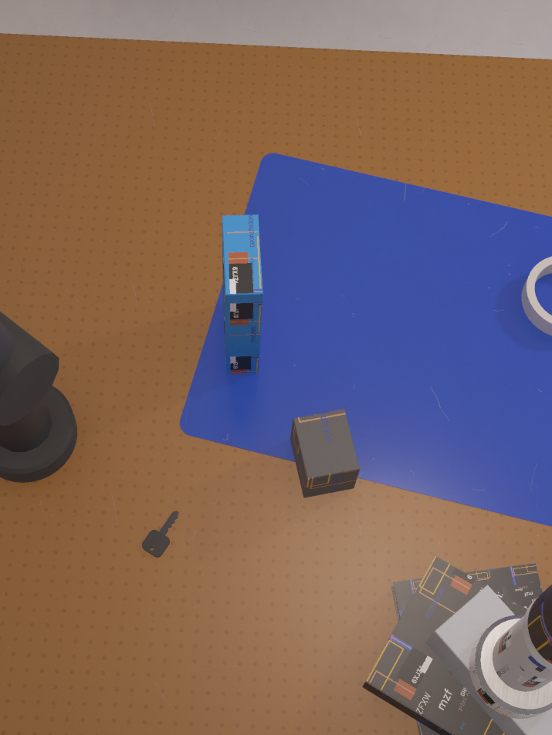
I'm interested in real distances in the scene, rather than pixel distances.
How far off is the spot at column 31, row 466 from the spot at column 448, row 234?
Approx. 54.5 cm
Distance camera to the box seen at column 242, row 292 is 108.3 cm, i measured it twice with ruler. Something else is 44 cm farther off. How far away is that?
152.3 cm
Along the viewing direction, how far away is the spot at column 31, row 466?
Approx. 116.1 cm
